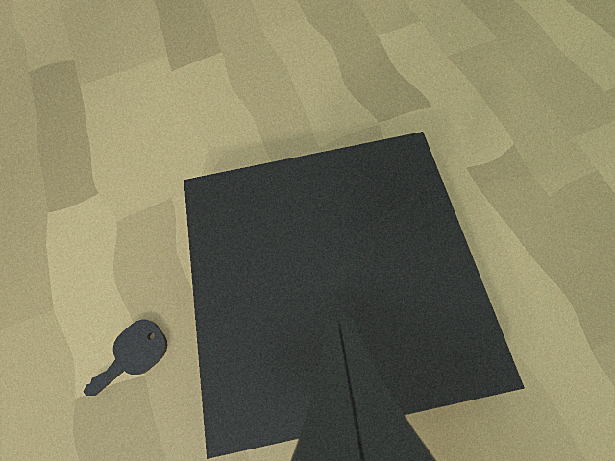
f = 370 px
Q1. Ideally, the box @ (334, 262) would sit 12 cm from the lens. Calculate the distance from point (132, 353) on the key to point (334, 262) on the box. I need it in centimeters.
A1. 12.1 cm

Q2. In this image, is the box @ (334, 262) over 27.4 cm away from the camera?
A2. nope

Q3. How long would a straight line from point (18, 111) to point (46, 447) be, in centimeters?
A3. 23.1 cm

